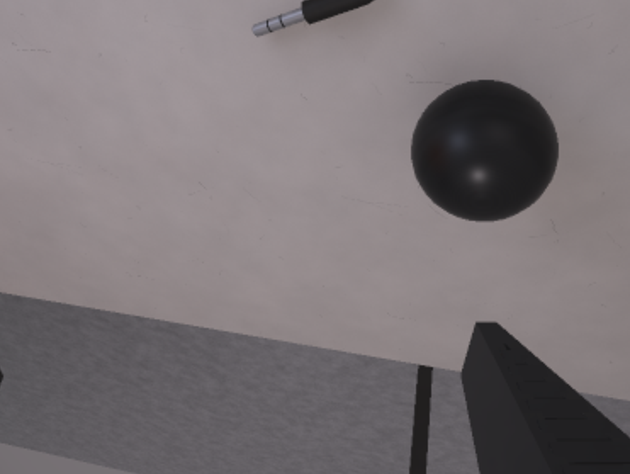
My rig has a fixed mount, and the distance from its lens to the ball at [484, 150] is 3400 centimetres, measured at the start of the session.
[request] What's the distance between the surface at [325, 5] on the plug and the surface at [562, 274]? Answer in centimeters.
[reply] 24 centimetres
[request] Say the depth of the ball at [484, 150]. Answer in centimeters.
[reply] It looks closer to 22 centimetres, so I'd double-check that 3400 centimetres.
